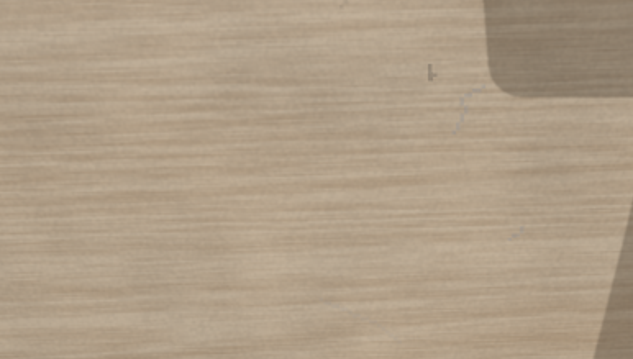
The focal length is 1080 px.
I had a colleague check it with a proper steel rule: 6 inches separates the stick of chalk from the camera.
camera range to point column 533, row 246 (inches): 6
